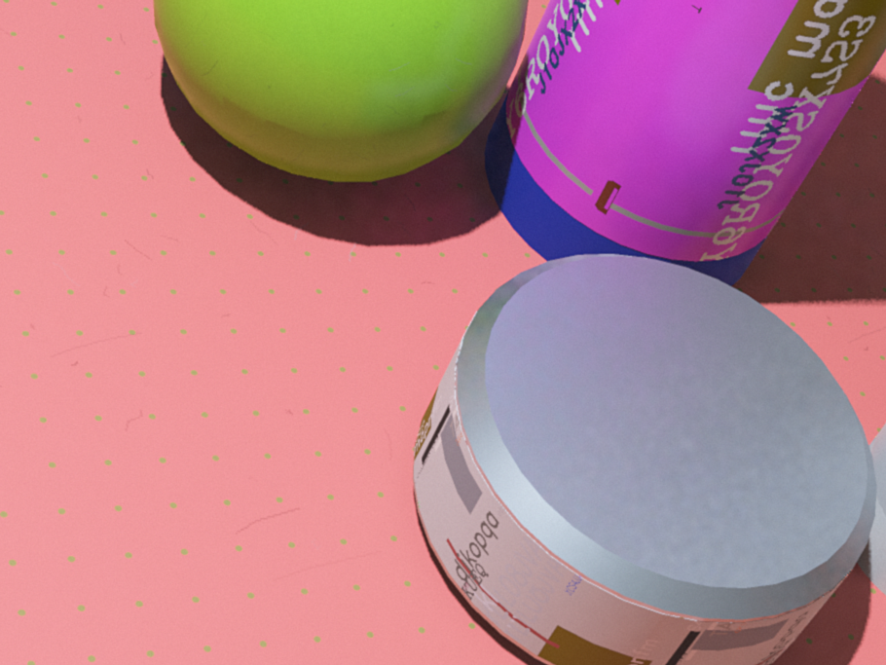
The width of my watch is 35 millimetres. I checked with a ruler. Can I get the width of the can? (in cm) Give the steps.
Depth ≈ 37.7 cm
Edge pixels: (445, 371), (841, 583)
Size in pixels = √((841 − 445)² + (583 − 371)²) = 449 px
Focal length ≈ 2060 px
Actual size = depth × size in pixels / focal length = 37.7 × 449 / 2060 = 8.2 cm
